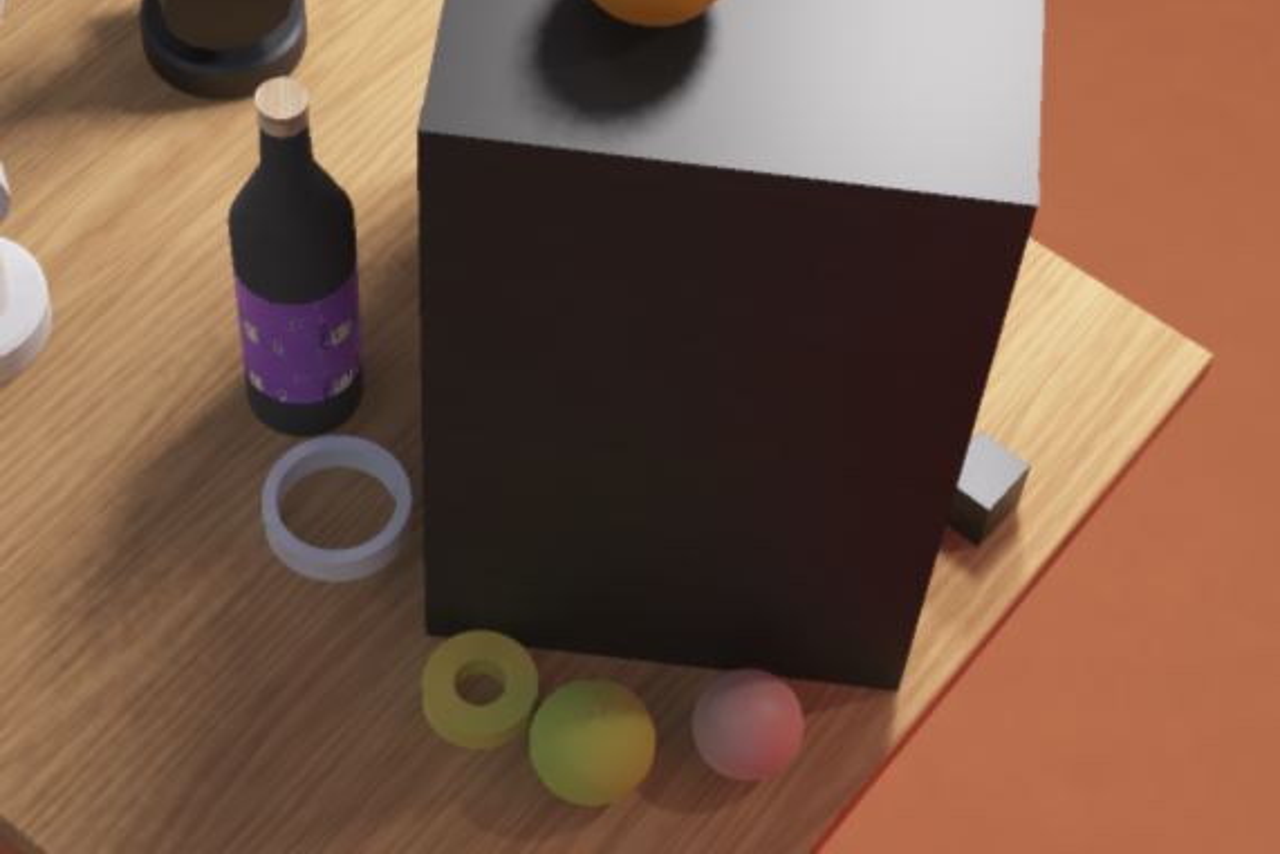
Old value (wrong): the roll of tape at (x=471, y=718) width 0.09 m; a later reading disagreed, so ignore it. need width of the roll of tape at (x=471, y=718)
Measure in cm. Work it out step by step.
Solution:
Depth: about 168.6 cm
Endpoints: (422, 689), (536, 689)
Size in pixels = 536 - 422 = 114 px
Focal length: about 2780 px
Real size = depth * size in pixels / focal length = 168.6 * 114 / 2780 = 6.9 cm
